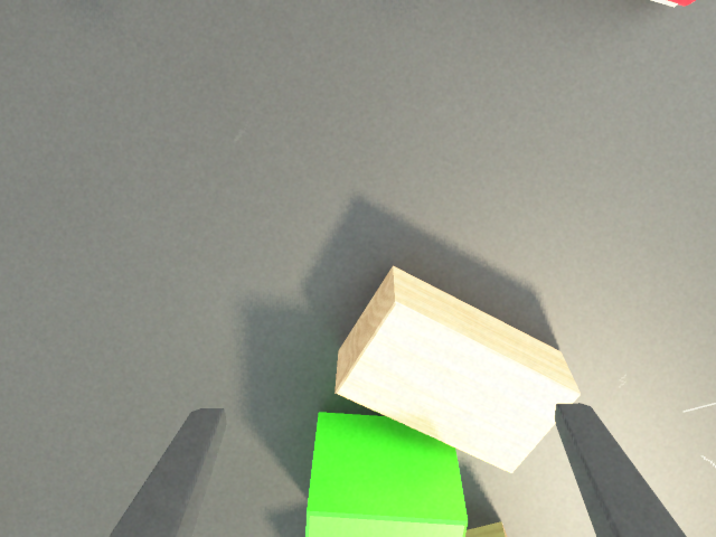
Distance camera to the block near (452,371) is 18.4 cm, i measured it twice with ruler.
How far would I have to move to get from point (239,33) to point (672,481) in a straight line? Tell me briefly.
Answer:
I get 20.8 cm.
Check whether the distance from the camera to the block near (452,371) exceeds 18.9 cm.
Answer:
No
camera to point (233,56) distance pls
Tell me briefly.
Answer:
The depth is 17 cm.
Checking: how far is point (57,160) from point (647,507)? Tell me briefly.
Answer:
I get 16.8 cm.
